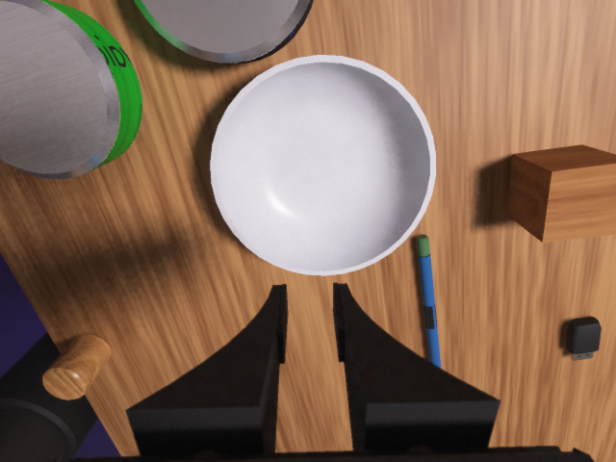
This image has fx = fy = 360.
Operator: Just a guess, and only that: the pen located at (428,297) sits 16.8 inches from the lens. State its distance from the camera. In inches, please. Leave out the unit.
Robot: 9.8
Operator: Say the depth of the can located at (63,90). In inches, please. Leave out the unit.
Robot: 6.8
